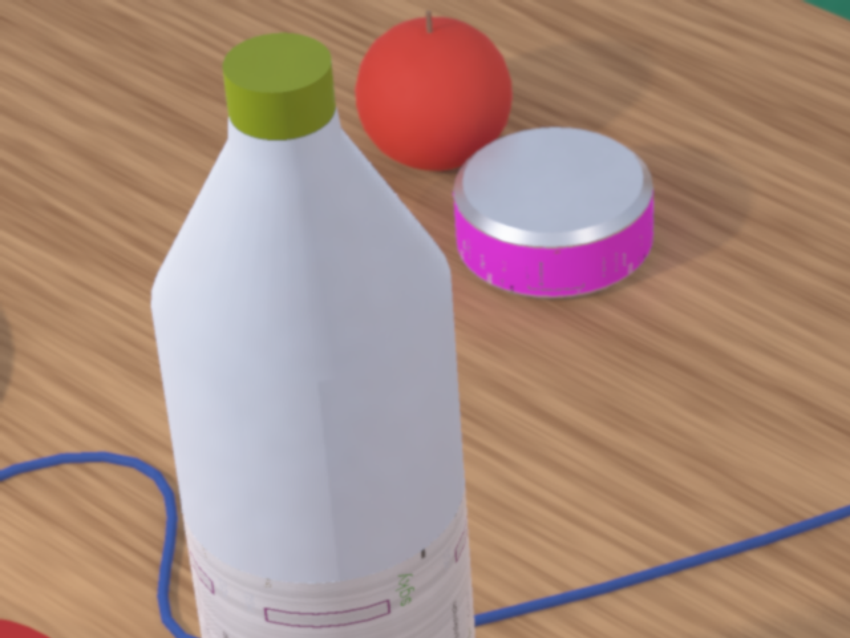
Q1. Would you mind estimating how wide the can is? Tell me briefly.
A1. Around 8.3 cm across.

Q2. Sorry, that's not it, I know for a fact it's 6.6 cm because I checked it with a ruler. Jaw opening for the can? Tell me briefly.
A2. 6.6 cm

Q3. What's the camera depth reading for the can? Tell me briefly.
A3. Depth: 95.9 cm.

